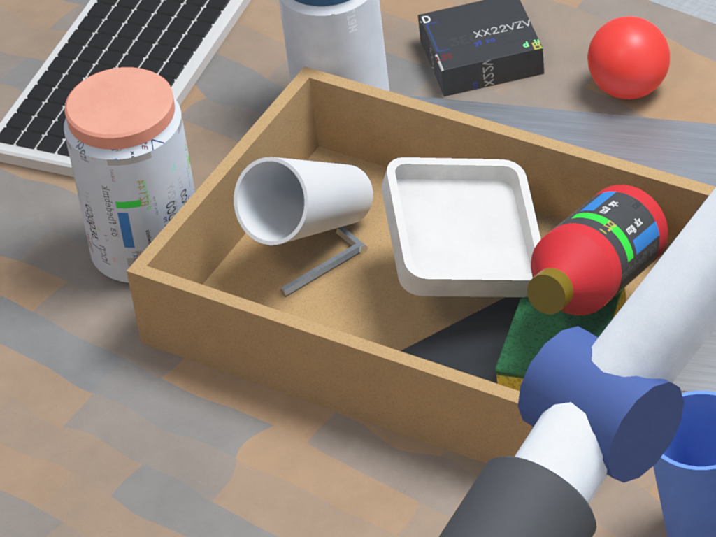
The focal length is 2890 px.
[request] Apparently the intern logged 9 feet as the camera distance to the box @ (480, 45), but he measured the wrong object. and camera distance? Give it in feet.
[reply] around 7.8 feet
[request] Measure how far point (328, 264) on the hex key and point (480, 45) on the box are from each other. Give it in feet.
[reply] around 0.9 feet
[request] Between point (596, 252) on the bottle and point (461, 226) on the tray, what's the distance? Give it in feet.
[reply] around 0.5 feet
